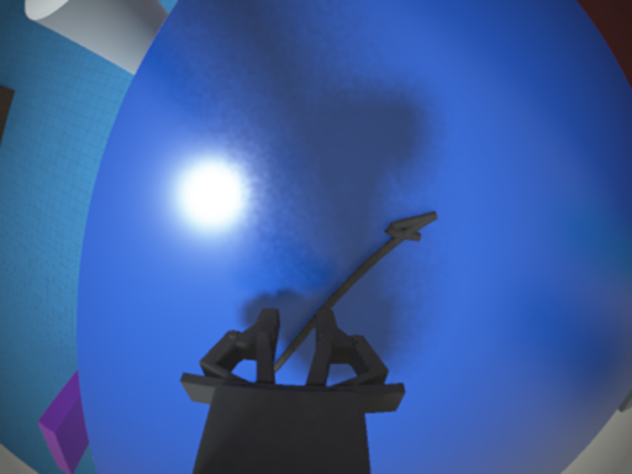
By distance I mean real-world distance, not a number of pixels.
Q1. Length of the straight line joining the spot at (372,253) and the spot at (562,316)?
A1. The vector from the spot at (372,253) to the spot at (562,316) has a length of 272 mm.

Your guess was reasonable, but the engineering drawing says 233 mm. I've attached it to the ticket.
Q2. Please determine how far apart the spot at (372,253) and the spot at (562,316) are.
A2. Measured in 3D, the distance from the spot at (372,253) to the spot at (562,316) is 233 mm.

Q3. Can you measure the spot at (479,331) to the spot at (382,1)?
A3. Straight-line distance, the spot at (479,331) to the spot at (382,1): 230 mm.

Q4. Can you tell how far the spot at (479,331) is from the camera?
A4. The distance from the camera to the spot at (479,331) is 177 mm.

